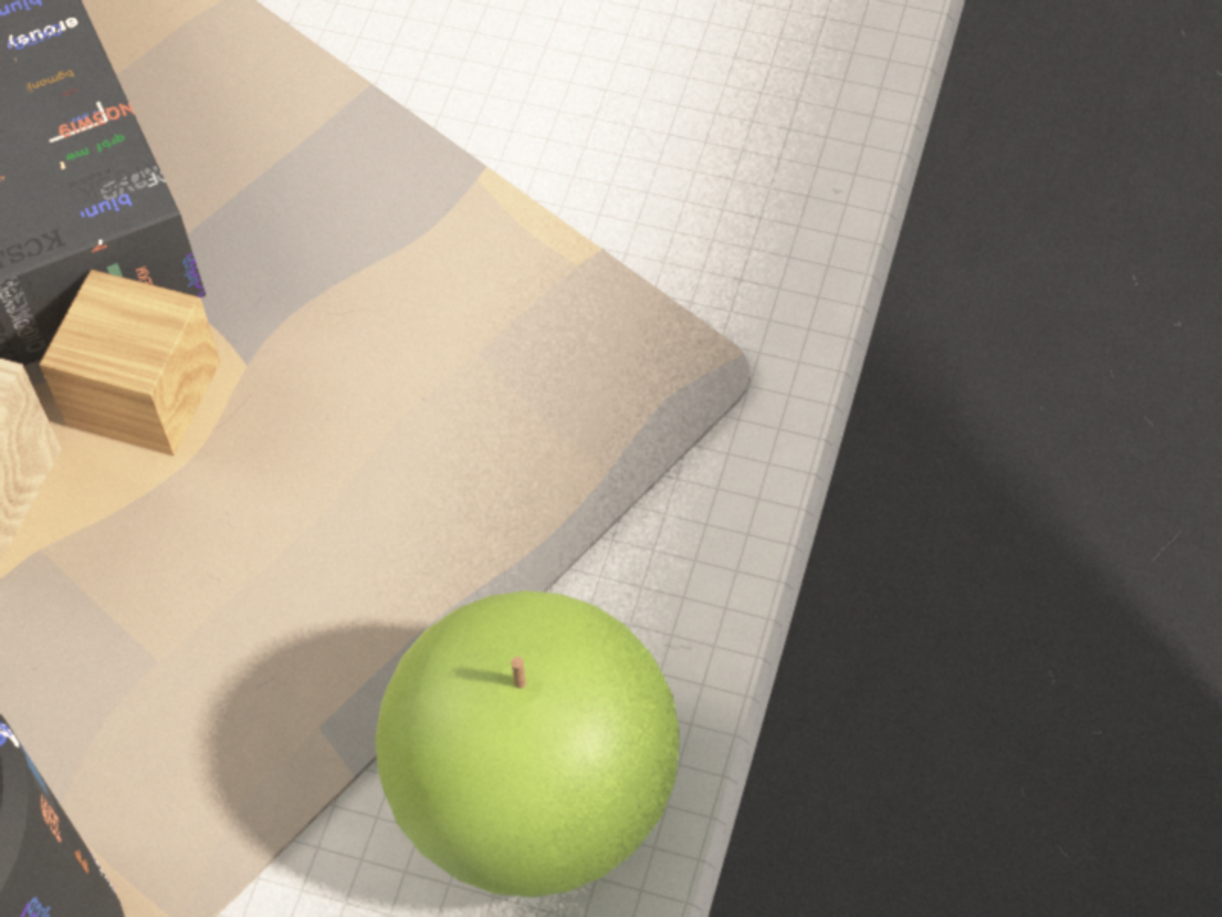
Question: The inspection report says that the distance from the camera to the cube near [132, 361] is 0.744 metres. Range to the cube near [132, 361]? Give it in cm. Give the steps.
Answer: Distance from the camera = 74.4 cm, as given
Answer: 74.4 cm
